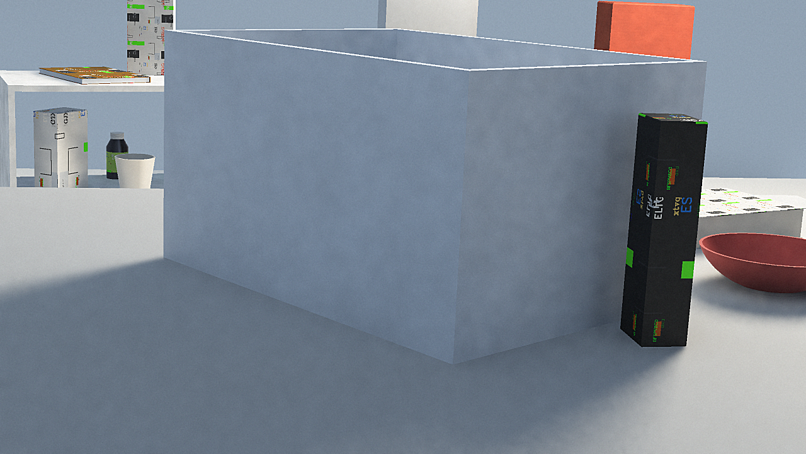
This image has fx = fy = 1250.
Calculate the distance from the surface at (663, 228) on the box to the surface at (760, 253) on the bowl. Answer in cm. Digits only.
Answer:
33.6
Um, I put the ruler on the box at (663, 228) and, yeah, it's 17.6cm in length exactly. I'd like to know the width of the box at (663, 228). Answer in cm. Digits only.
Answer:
5.3
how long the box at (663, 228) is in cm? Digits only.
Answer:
17.6
